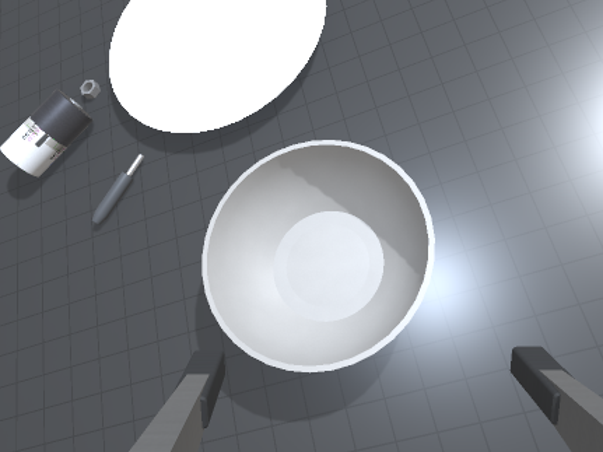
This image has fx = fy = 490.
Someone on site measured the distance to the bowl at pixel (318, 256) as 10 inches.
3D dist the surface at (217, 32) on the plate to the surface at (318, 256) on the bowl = 6.8 inches
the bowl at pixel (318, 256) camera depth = 10 inches
